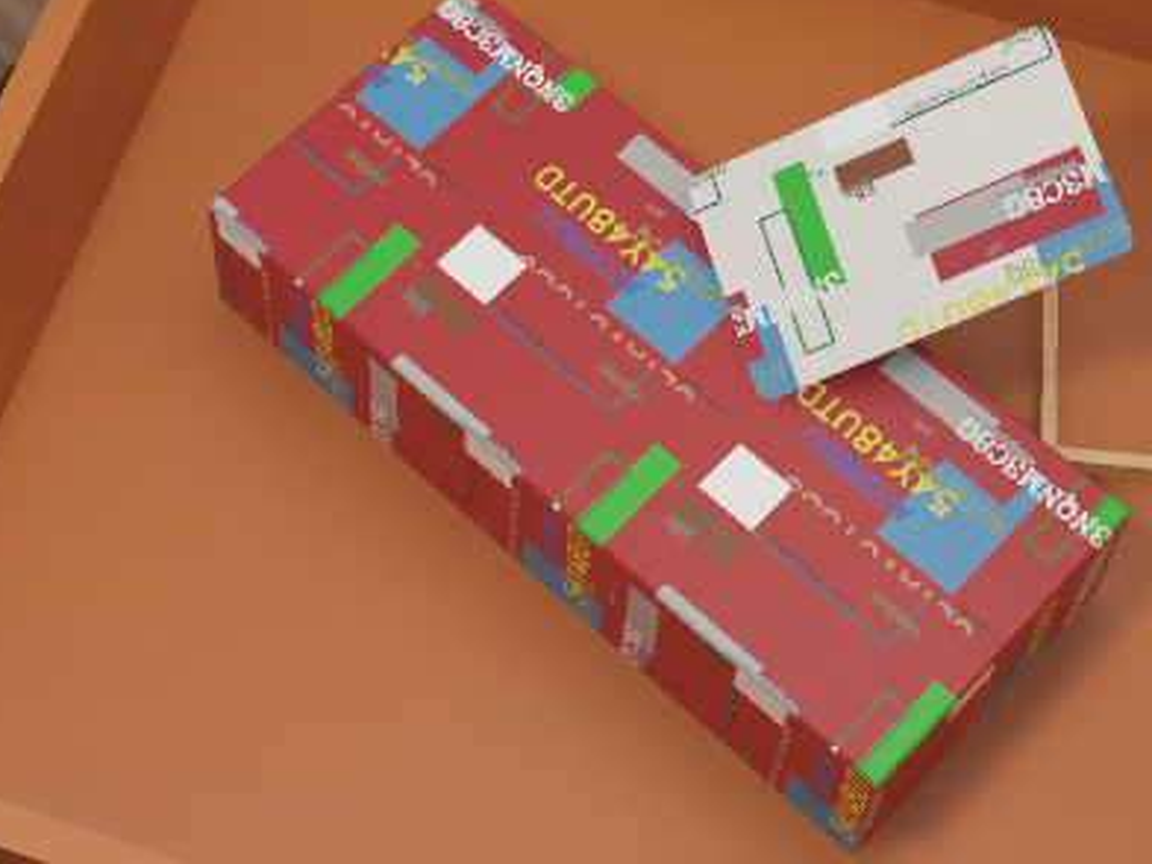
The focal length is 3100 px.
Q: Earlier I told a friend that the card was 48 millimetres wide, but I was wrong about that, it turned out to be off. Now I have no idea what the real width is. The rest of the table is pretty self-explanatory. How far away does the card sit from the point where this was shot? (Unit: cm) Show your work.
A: True size ≈ 5.4 cm
Endpoints: (858, 102), (951, 325)
Apparent size = √((951 - 858)² + (325 - 102)²) = 242 px
Distance = focal length · true size / apparent size = 3100 · 5.4 / 242 = 69.2 cm
